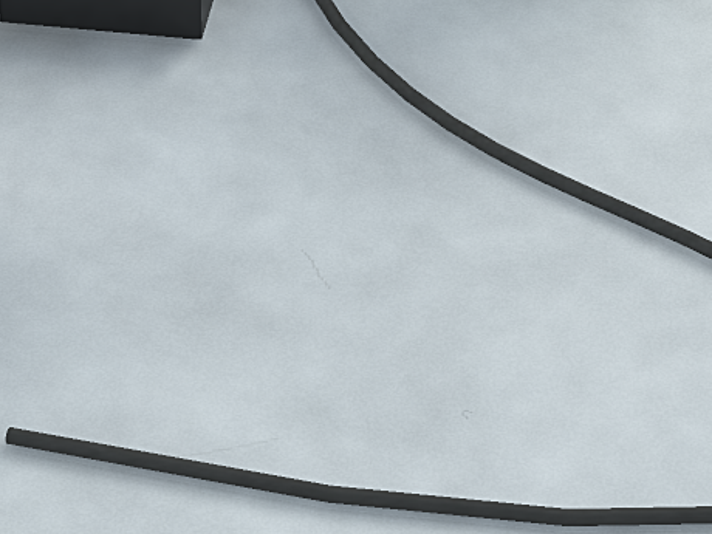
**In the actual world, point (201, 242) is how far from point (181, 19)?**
3.7 inches.

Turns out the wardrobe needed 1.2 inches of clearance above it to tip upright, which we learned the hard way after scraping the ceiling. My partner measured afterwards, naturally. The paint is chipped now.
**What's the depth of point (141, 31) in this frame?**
35.6 inches.

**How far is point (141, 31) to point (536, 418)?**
7.7 inches.

